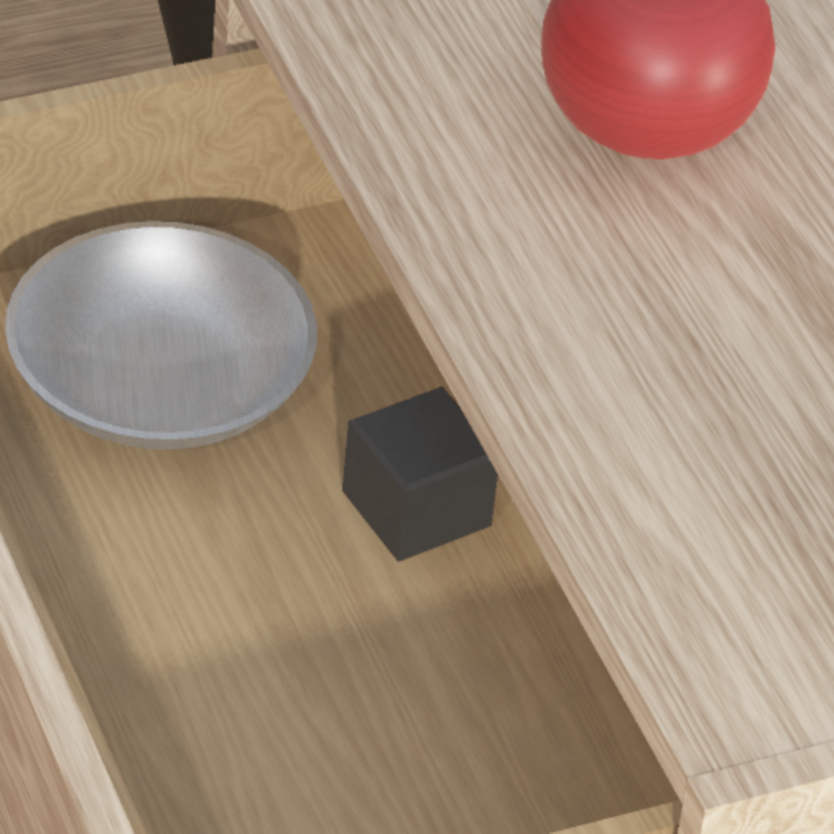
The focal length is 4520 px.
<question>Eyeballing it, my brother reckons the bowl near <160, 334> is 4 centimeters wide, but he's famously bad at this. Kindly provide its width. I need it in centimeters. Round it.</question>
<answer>The true width of the bowl near <160, 334> is 10 centimeters.</answer>
